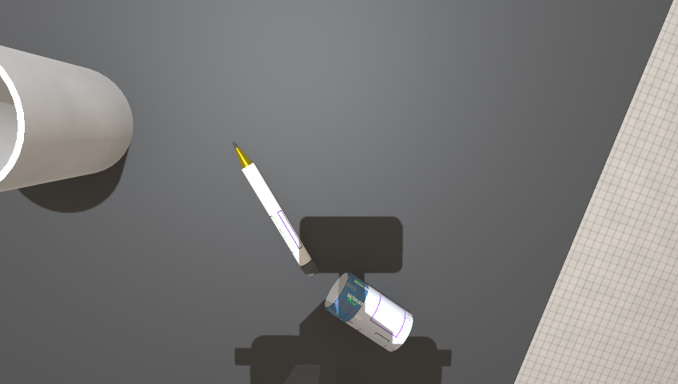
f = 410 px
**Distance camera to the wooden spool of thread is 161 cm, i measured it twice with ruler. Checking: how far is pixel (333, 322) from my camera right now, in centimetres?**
Around 33 cm.

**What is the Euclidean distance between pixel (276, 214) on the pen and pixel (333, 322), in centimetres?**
The distance is about 10 cm.

